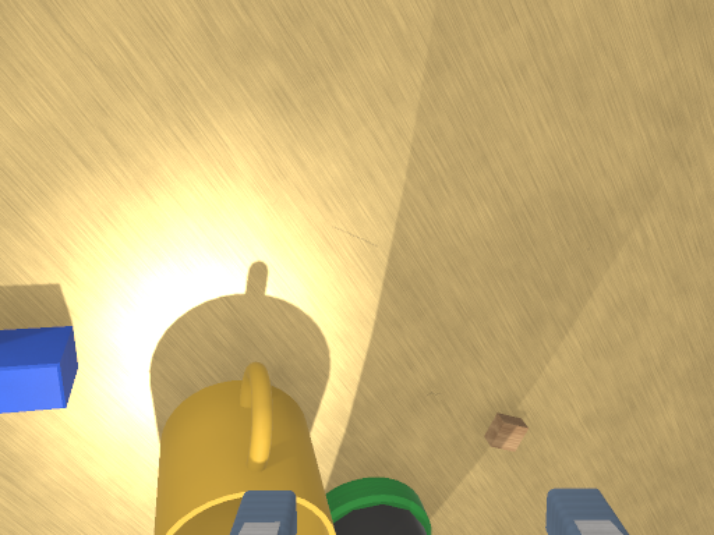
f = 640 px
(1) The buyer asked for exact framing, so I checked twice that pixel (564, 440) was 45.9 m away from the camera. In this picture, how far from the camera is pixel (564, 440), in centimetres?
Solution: It looks closer to 45.9cm, so I'd double-check that 45.9 m.
